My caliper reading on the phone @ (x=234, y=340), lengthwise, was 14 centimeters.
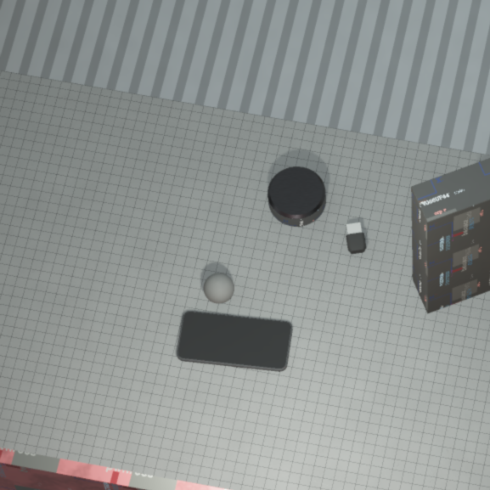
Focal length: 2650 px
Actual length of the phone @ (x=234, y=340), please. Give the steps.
Physical size = 14.0 cm (given)
Answer: 14.0 cm
